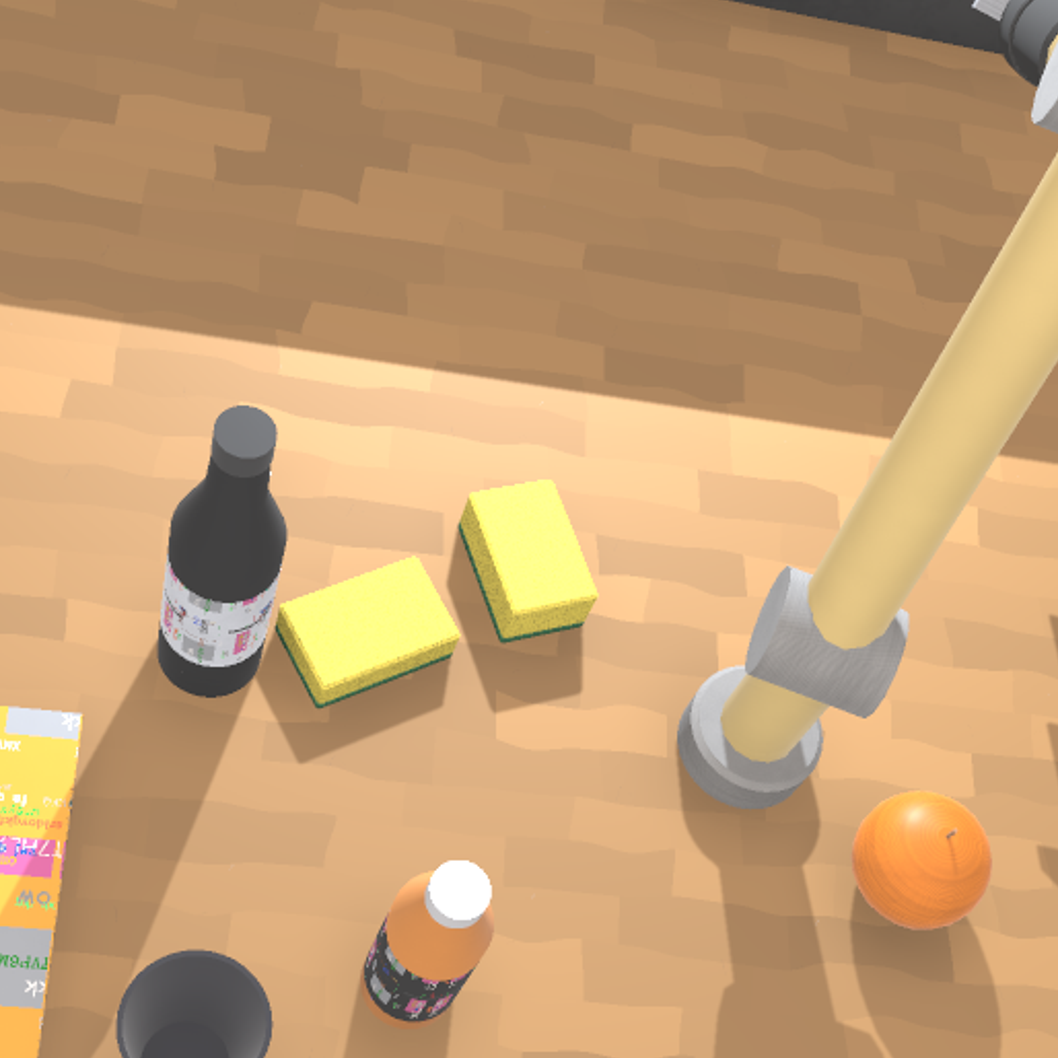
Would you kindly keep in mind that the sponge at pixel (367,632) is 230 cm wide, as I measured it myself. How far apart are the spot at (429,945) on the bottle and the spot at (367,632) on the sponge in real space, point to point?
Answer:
23.4 cm
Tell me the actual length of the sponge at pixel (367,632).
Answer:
9.5 cm
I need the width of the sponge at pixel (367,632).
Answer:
230 cm can't be right. It looks like about 6.4 cm.
